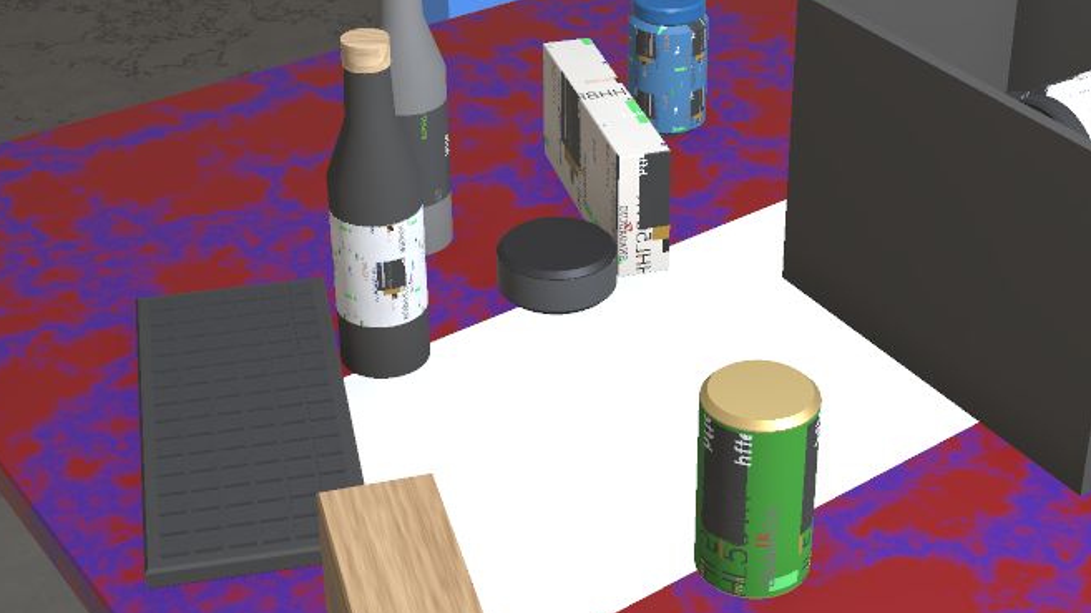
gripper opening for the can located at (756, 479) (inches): 2.5
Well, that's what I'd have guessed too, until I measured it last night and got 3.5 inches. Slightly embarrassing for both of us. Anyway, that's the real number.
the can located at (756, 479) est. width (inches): 3.5
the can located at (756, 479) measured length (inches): 7.3
